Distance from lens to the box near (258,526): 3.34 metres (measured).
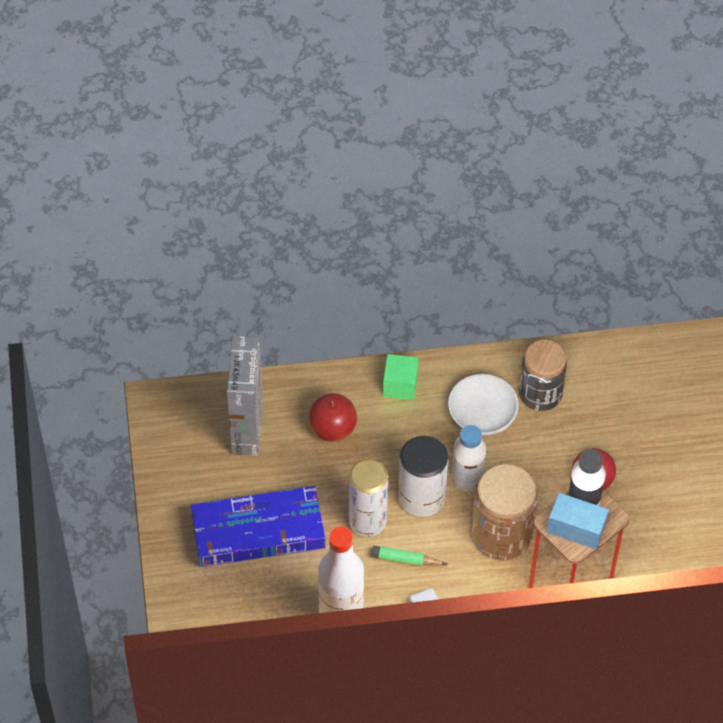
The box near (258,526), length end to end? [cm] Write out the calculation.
Depth ≈ 334.0 cm, as given
Edges: (195, 535), (321, 516)
Span in pixels = sqrt((321 - 195)^2 + (535 - 516)^2) = 127 px
Focal length ≈ 2410 px
Actual span = depth * span in pixels / focal length = 334.0 * 127 / 2410 = 17.6 cm
